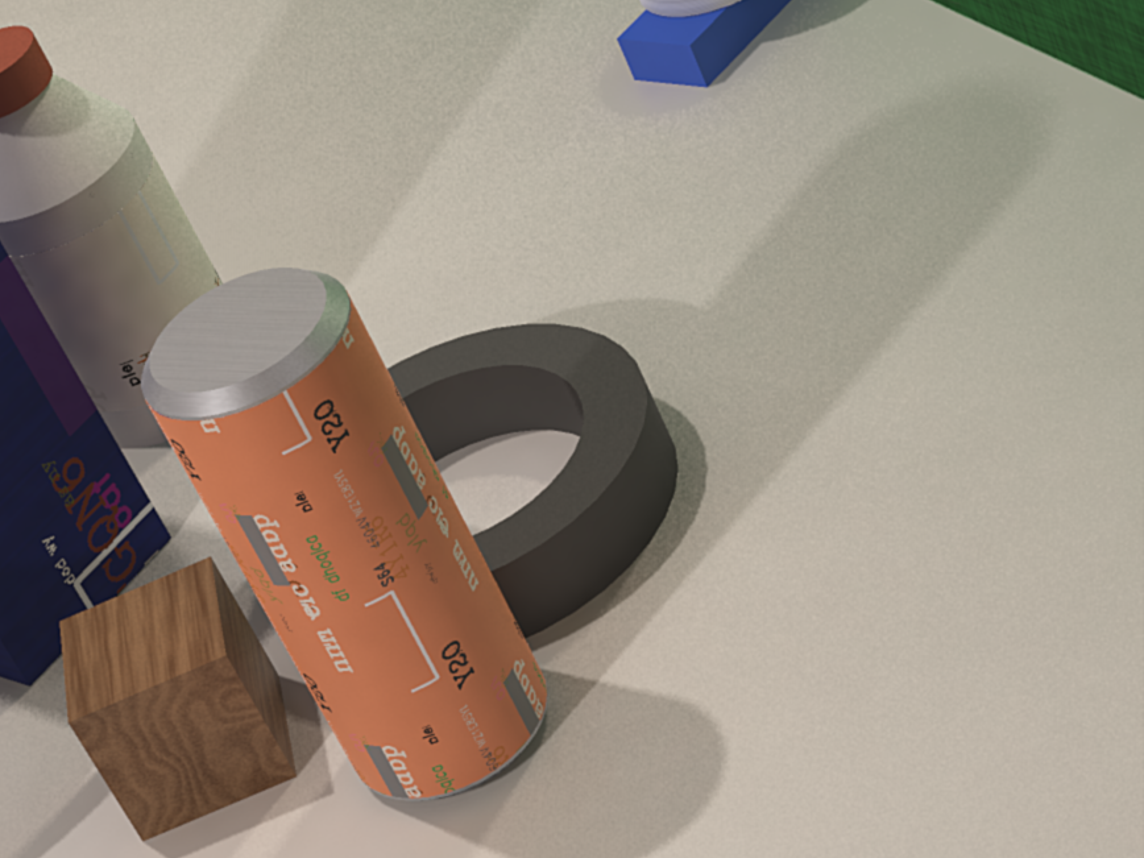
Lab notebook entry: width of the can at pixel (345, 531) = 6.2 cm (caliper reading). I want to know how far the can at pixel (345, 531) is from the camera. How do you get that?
Real span ~ 6.2 cm (from the question)
Edge pixels: (252, 585), (446, 485)
Span in pixels = sqrt((446 - 252)**2 + (585 - 485)**2) = 218 px
Focal length ~ 3210 px
Distance = focal length * real span / span in pixels = 3210 * 6.2 / 218 = 91.3 cm
